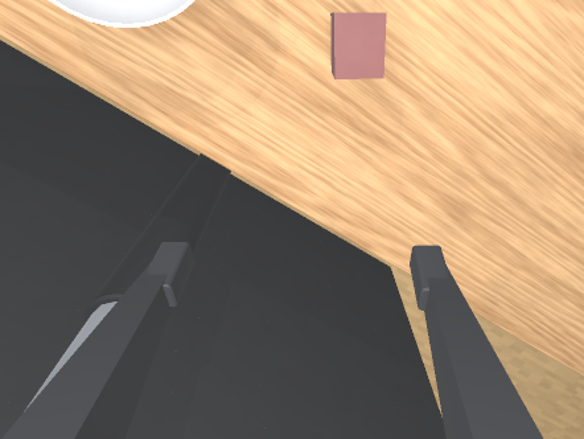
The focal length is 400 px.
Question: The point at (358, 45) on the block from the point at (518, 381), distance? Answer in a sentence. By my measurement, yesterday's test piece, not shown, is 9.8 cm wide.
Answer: I'd say 190.4 cm.

